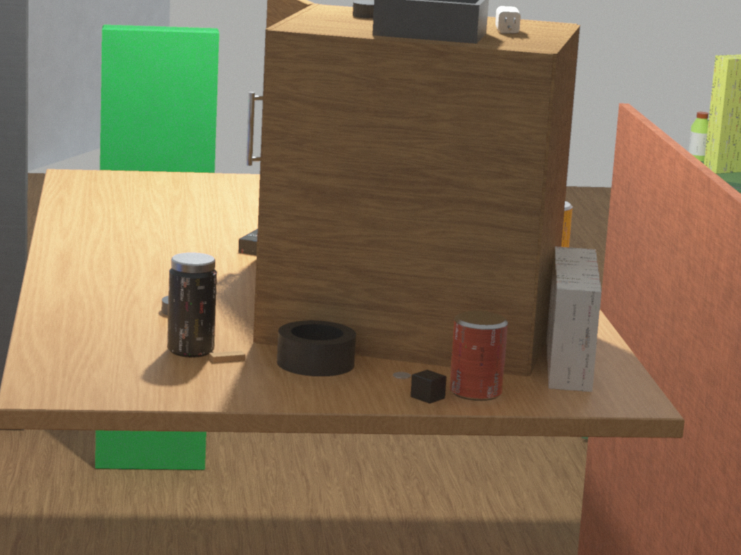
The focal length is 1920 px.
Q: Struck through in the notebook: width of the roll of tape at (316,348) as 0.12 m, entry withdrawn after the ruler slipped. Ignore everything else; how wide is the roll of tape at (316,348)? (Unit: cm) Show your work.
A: Distance from the camera ≈ 273.7 cm
Edge pixels: (277, 346), (354, 350)
Size in the image = √((354 − 277)² + (350 − 346)²) = 77 px
Real size = distance from the camera × size in the image / focal length = 273.7 × 77 / 1920 = 11.0 cm
